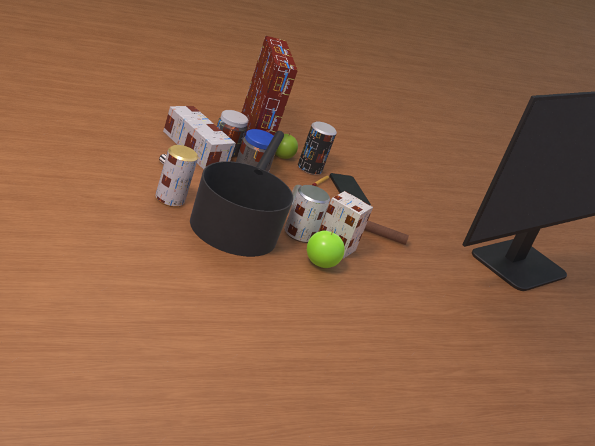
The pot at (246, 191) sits 2.21 m from the camera.
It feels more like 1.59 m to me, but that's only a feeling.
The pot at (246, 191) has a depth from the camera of 2.21 m.
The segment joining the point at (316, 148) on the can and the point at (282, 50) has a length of 0.25 m.
